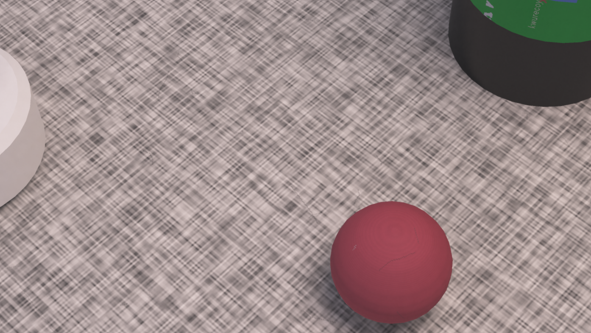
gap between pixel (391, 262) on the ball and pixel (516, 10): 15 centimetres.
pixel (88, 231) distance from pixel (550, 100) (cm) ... 25
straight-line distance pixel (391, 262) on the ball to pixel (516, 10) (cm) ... 15
